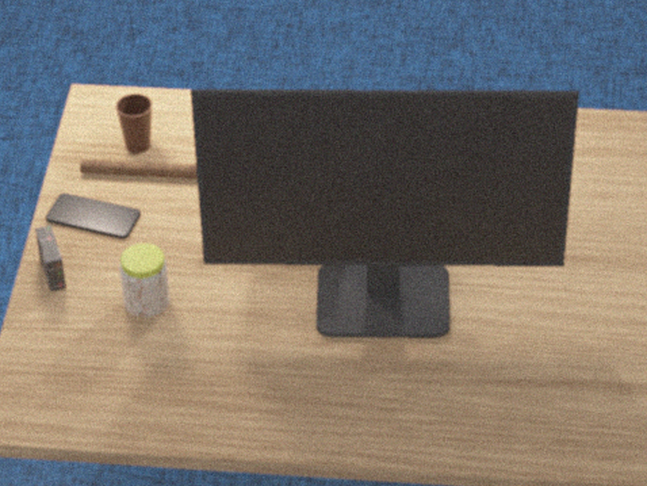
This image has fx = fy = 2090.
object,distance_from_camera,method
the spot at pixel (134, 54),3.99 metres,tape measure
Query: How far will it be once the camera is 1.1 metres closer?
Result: 2.89 metres
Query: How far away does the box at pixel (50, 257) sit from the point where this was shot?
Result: Approximately 2.65 metres
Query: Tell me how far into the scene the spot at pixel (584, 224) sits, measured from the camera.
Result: Approximately 2.75 metres
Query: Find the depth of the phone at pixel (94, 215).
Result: Approximately 2.77 metres
